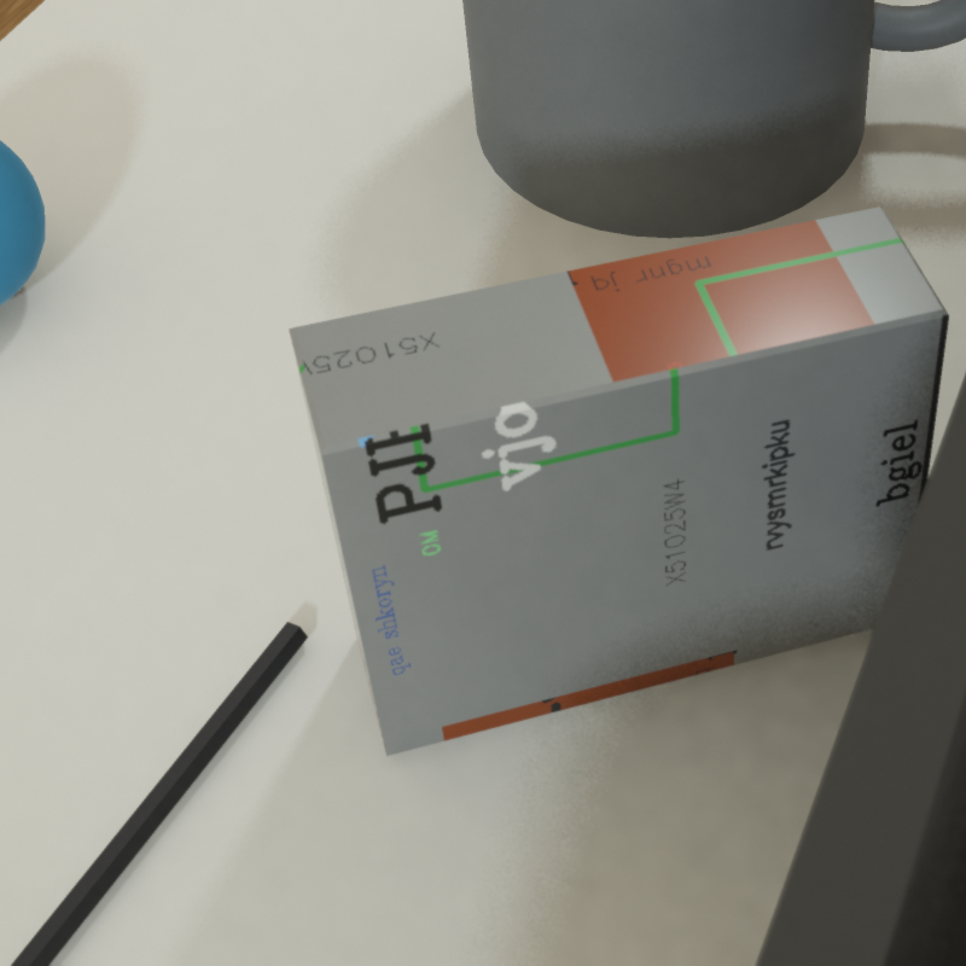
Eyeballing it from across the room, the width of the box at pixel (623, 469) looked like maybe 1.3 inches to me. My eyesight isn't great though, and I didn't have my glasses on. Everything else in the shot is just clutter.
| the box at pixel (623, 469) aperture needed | 3.7 inches |
